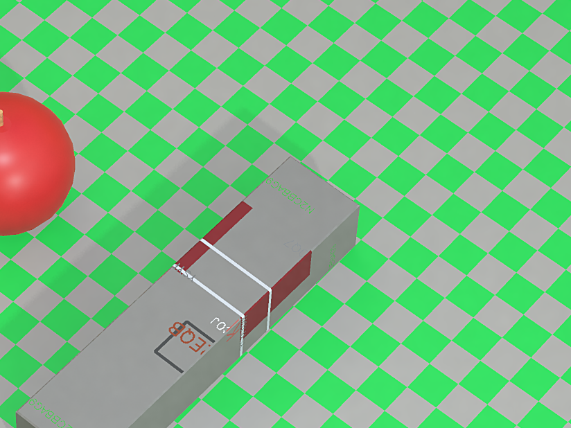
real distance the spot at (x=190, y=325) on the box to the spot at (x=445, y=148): 0.2m.
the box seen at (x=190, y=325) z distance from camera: 1.5m.
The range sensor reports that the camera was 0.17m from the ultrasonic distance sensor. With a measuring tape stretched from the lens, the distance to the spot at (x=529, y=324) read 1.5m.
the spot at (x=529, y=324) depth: 1.5m.
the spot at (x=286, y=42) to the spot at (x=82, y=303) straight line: 0.2m.
